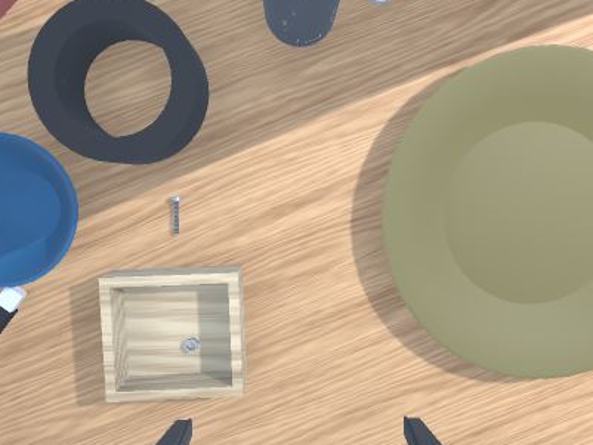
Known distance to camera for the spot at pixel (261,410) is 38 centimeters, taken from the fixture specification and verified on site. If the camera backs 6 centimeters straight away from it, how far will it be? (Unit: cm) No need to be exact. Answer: 44 centimeters.
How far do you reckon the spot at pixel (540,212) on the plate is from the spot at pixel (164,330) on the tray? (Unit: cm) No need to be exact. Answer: 30 centimeters.
